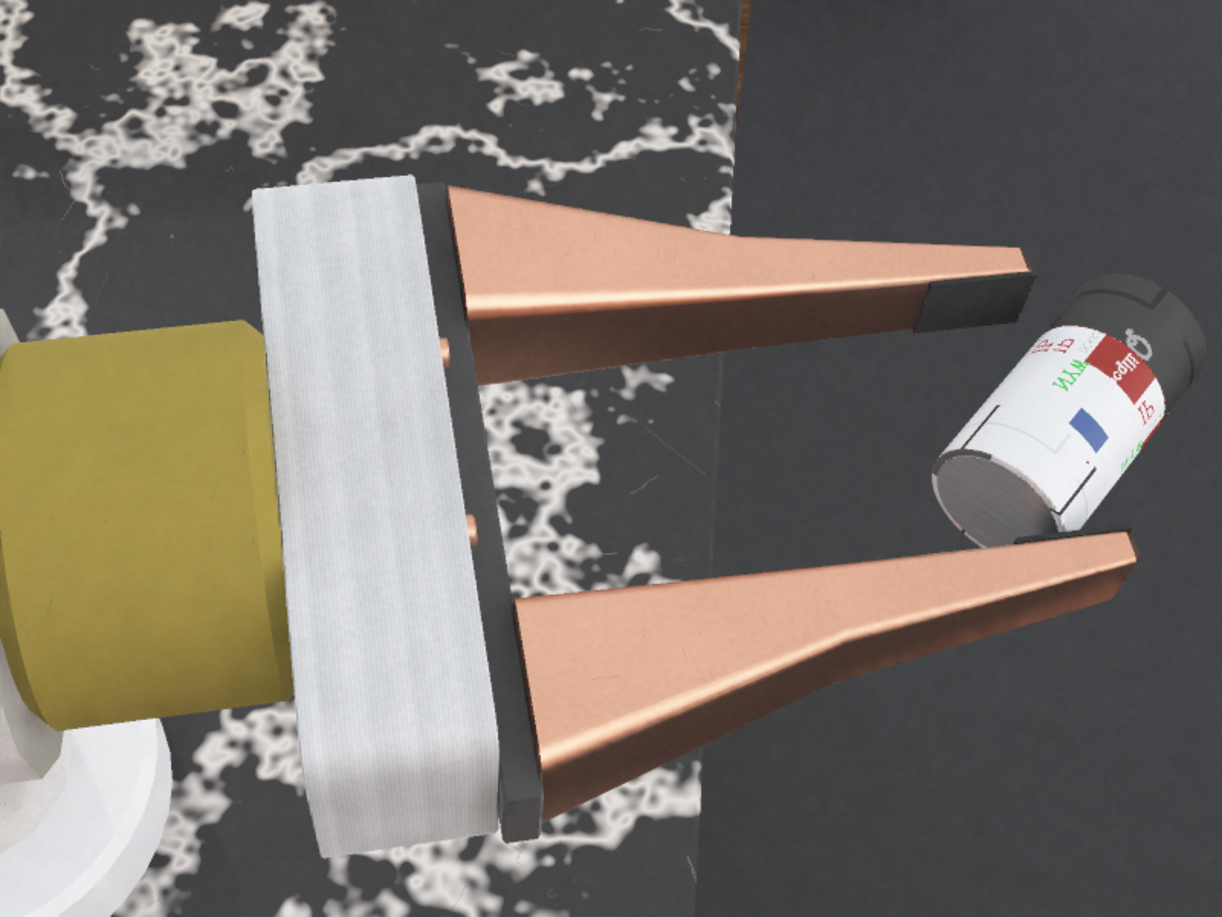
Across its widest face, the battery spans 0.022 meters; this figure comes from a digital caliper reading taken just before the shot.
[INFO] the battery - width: 0.022 meters
